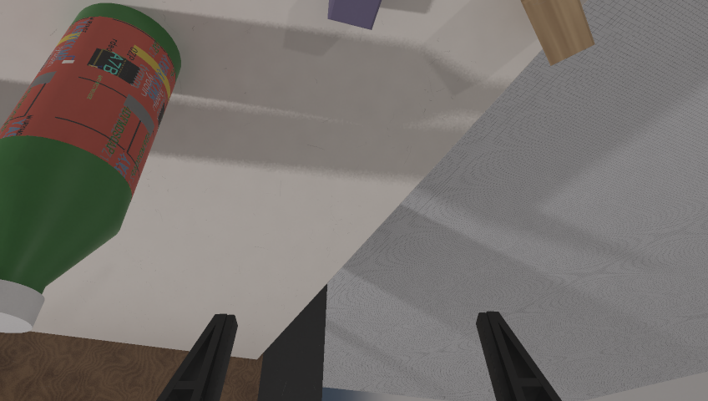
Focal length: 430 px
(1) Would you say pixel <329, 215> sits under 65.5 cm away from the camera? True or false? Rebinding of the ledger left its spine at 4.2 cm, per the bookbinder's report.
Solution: True.
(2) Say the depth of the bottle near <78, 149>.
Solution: Relative to the camera, the bottle near <78, 149> sits at a depth of 20.7 cm.
